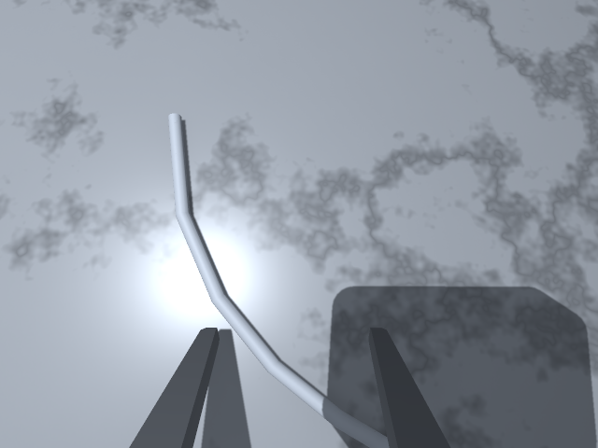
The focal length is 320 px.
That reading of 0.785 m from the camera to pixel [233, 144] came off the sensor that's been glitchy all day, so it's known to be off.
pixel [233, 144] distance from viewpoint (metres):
0.14
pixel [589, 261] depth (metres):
0.13
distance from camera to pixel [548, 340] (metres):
0.122
